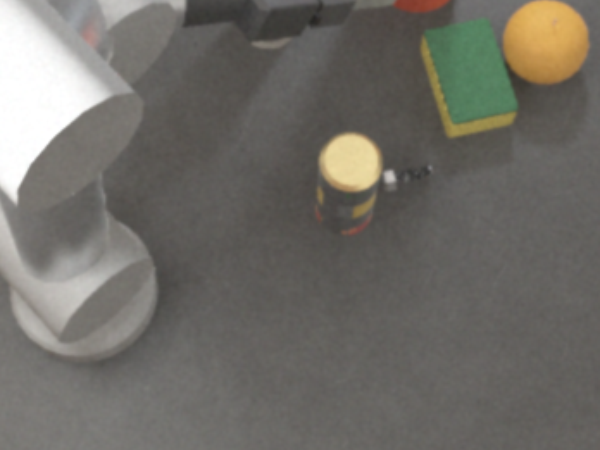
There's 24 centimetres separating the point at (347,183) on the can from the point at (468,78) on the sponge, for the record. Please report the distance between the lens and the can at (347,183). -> 117 centimetres.
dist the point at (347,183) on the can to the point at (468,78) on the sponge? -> 24 centimetres.
